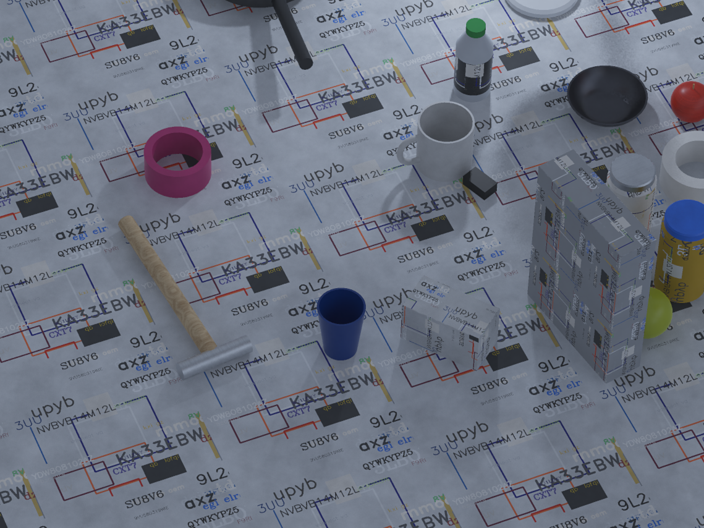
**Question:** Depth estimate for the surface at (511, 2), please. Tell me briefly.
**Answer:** Looks like 5.45 metres.

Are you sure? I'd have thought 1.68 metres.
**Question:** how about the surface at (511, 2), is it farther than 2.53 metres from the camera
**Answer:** yes

